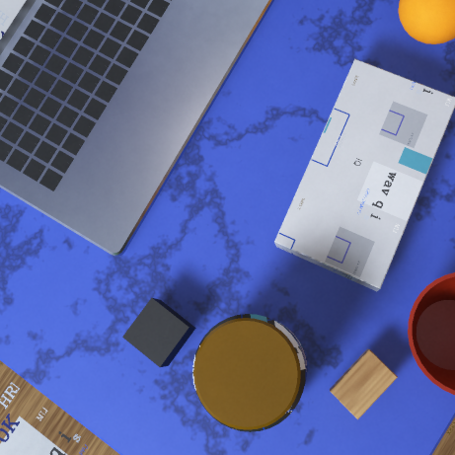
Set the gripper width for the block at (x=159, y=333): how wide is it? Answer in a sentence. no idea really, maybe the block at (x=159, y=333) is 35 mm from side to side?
I'd say 43 mm.

